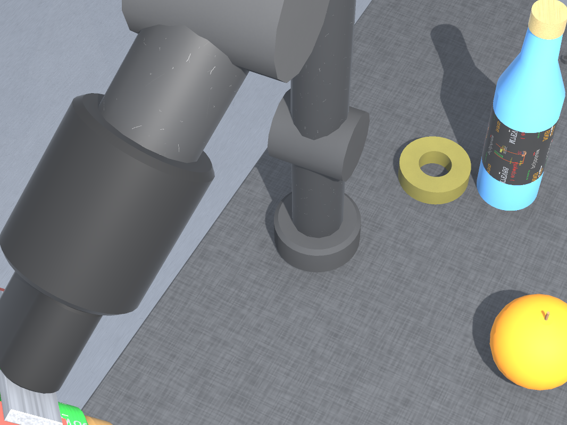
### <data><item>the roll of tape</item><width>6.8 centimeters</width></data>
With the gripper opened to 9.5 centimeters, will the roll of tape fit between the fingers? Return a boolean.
true

